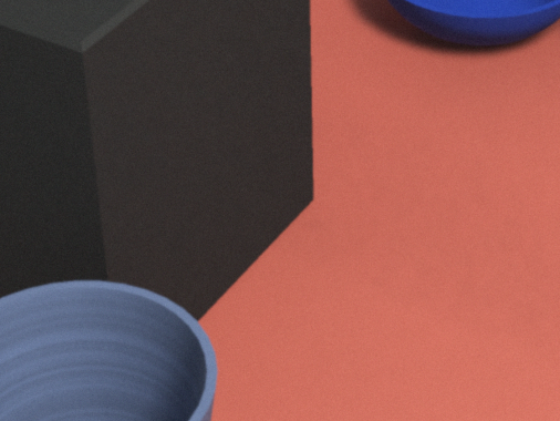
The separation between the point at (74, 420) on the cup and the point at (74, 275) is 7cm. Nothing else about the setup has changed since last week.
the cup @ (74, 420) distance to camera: 75cm
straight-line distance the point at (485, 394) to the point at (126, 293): 20cm
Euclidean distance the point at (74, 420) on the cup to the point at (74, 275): 7cm
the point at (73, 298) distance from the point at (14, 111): 9cm
